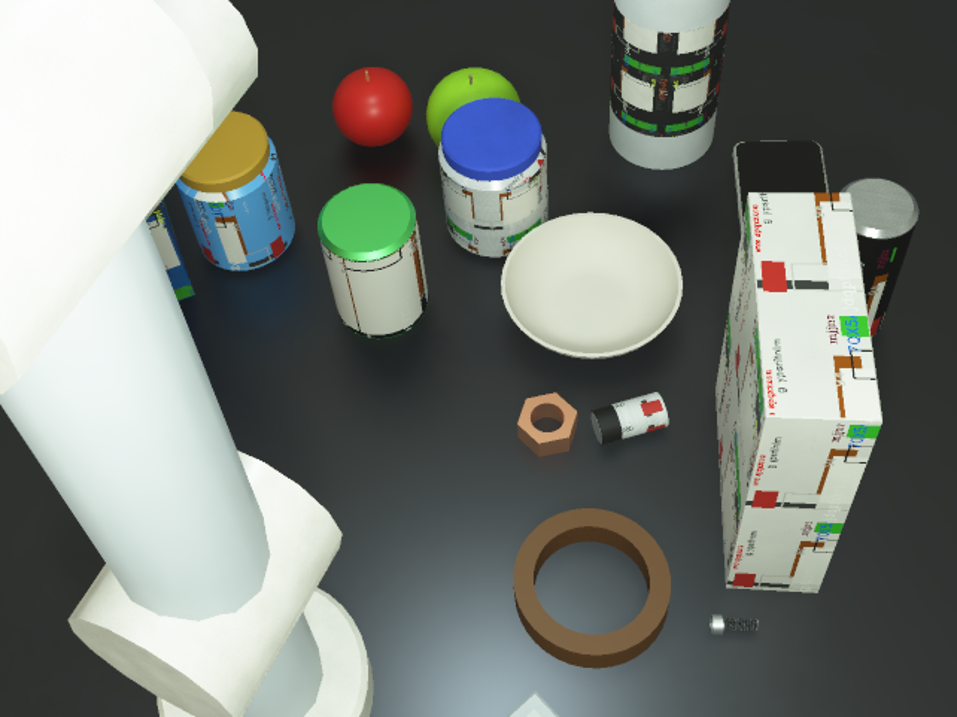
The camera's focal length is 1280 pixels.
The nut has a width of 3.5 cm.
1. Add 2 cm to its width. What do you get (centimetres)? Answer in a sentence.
That comes to 5.5 cm.
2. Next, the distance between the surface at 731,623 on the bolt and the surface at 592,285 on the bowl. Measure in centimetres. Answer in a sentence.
I get 23.4 cm.
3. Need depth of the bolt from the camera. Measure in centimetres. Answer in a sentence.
The camera is 67.6 cm from the bolt.
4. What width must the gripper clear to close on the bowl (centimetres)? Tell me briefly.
11.1 cm wide.
